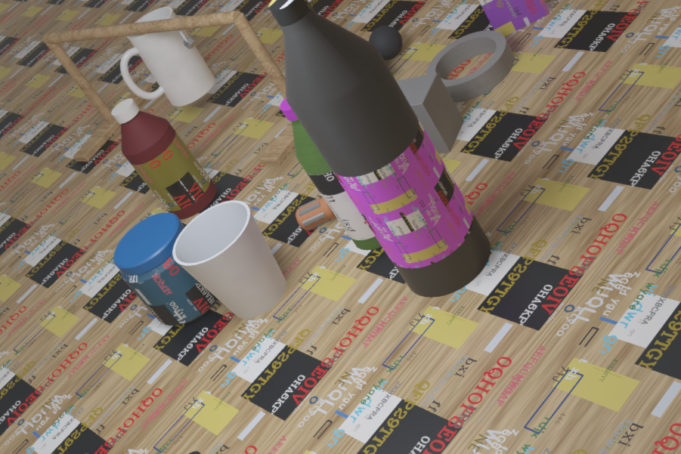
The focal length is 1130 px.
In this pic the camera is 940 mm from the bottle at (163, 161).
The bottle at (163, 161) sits 940 mm from the camera.
